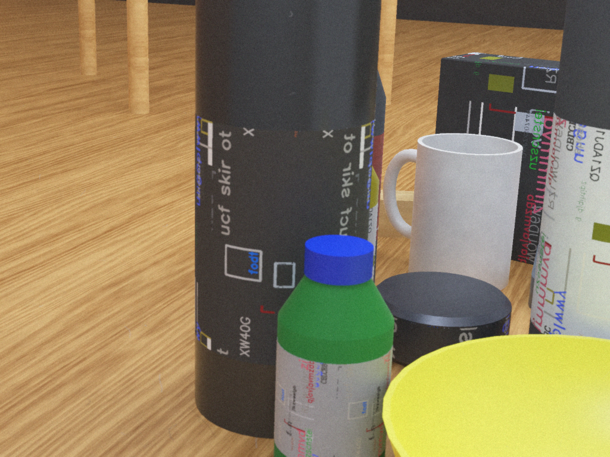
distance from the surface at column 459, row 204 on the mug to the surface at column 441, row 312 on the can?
129 millimeters
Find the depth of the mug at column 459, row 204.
Approximately 645 millimeters.
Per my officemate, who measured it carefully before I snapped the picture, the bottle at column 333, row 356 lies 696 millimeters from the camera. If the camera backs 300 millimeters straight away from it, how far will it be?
It works out to 996 millimeters.
